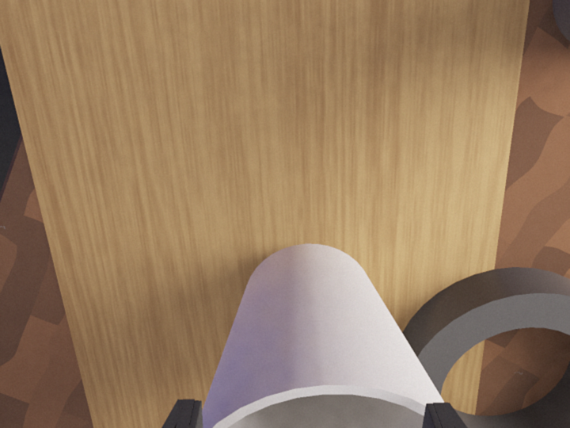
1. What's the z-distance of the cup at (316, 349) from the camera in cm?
15 cm.
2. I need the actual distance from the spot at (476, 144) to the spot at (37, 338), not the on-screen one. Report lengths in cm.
23 cm.
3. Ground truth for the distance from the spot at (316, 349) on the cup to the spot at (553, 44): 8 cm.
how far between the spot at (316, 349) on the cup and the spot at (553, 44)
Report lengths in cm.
8 cm.
